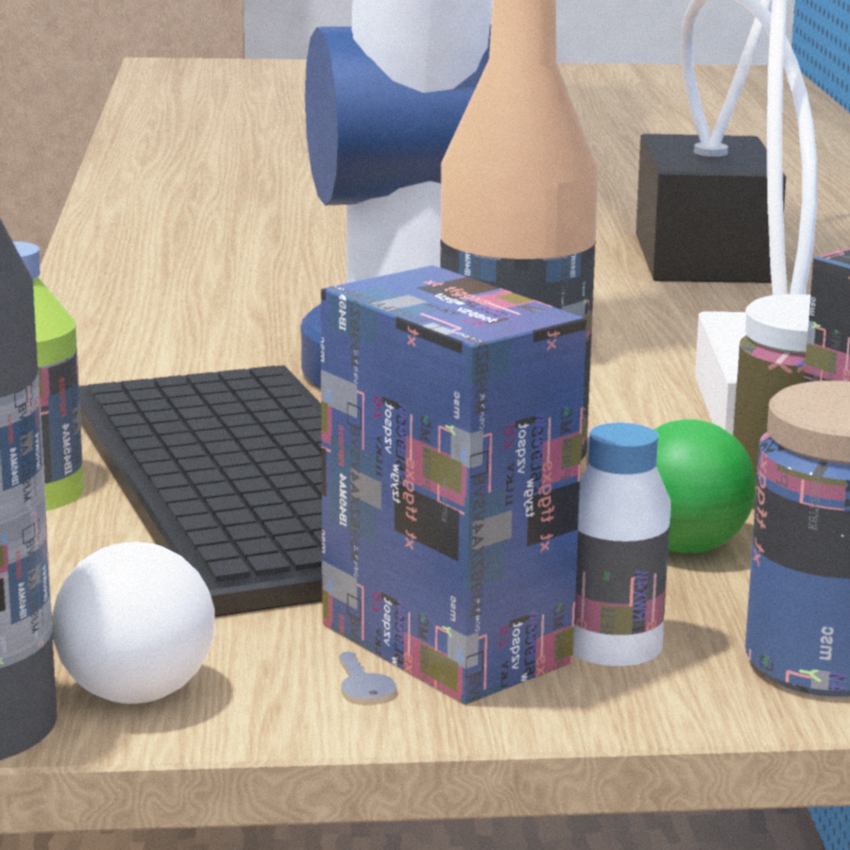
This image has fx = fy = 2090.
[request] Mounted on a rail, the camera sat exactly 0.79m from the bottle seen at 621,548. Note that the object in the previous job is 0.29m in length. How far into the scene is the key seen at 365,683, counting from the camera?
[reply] Depth: 0.78m.
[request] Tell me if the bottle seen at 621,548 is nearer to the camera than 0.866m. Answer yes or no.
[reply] yes
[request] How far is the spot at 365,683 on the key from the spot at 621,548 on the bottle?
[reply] It comes to 0.109m.
